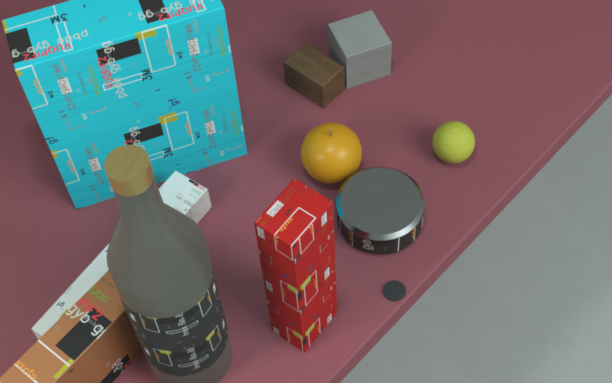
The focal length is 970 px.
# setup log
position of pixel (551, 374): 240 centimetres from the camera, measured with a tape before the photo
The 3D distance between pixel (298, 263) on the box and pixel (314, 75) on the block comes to 44.1 centimetres.
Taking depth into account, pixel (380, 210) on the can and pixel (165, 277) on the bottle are 39.3 centimetres apart.
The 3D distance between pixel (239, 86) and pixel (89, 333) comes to 49.9 centimetres.
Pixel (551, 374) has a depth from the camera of 240 centimetres.
